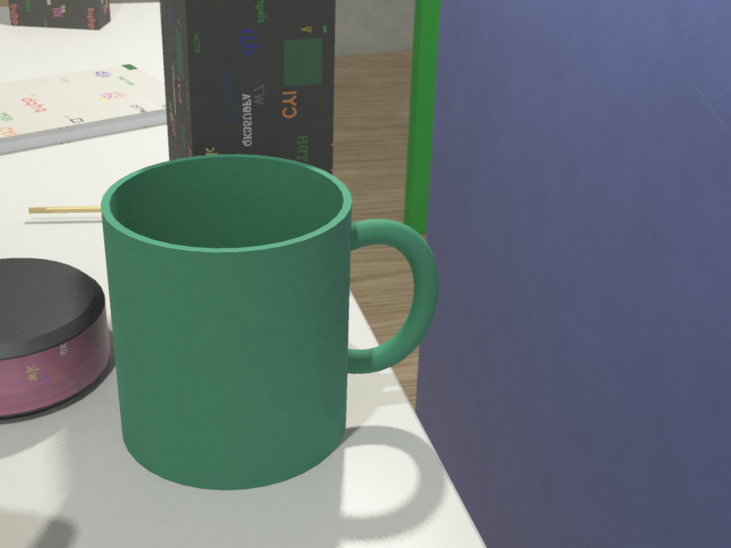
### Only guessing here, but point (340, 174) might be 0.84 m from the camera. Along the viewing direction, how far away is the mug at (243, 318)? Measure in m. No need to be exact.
0.35 m

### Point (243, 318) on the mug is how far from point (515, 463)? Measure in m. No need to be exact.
0.78 m

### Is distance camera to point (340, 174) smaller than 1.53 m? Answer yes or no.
No

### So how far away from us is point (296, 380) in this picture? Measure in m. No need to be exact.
0.37 m

